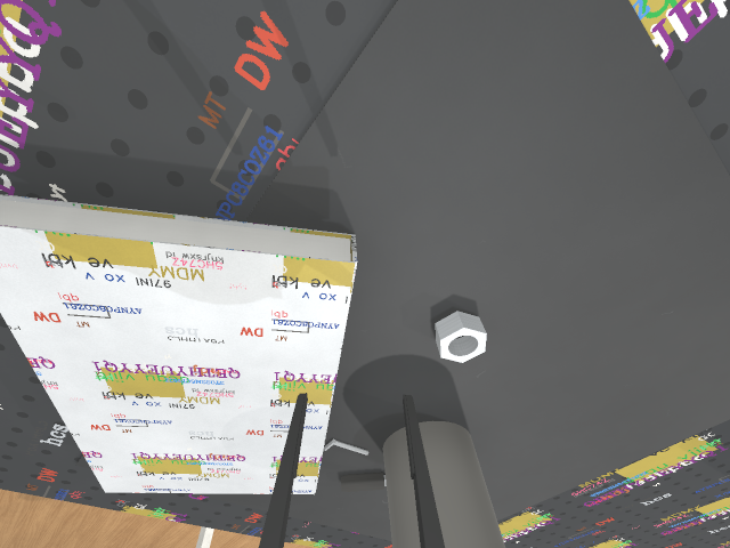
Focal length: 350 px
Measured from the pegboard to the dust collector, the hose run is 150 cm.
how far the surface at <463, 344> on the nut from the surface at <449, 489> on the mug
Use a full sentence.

A string stretched from the surface at <463, 344> on the nut to the surface at <449, 489> on the mug would measure 9.9 cm.

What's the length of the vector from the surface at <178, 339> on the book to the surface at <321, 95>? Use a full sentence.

The straight-line distance between the surface at <178, 339> on the book and the surface at <321, 95> is 12.8 cm.

